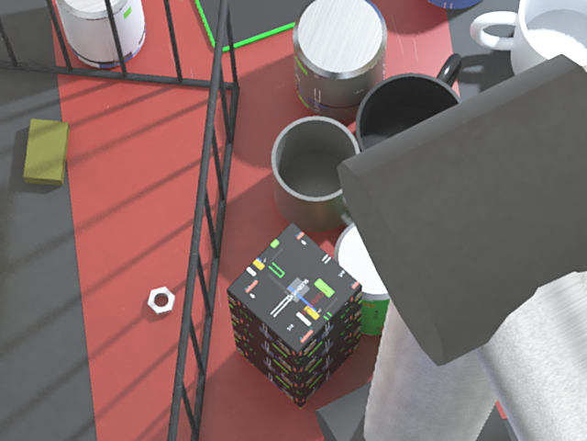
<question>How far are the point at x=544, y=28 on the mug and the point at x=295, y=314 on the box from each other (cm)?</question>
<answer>40.3 cm</answer>
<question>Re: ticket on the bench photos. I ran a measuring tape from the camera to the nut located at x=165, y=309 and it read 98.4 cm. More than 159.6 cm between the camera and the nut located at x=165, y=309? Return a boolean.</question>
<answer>False</answer>
